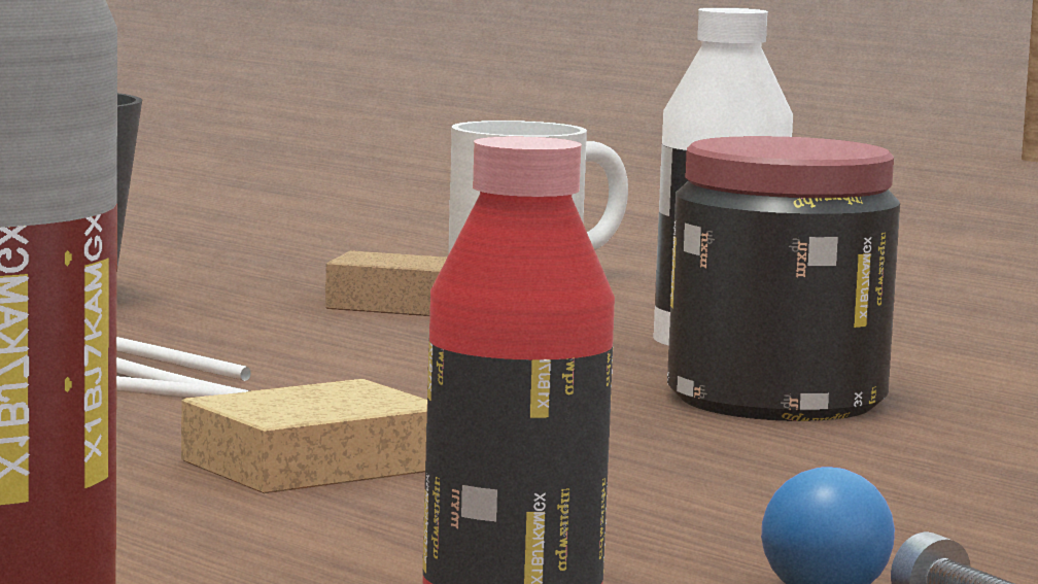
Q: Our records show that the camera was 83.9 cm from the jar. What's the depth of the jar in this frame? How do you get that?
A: Distance = 83.9 cm (from the question)
There's nothing to calculate: the depth is 83.9 cm.
